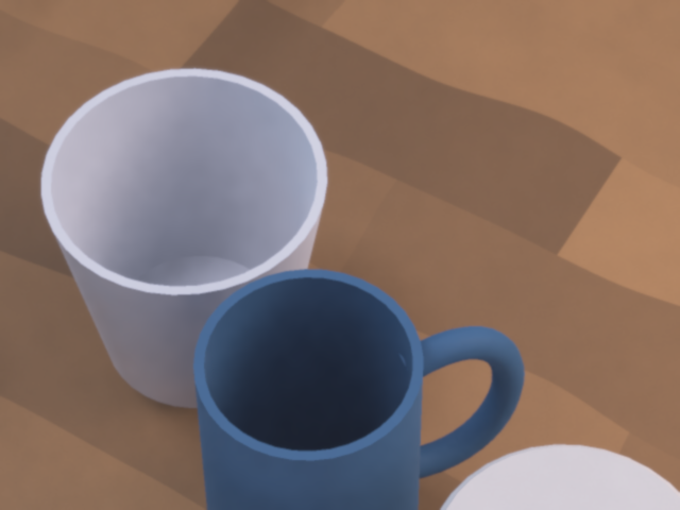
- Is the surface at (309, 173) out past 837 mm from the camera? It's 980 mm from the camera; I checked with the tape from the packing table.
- Yes
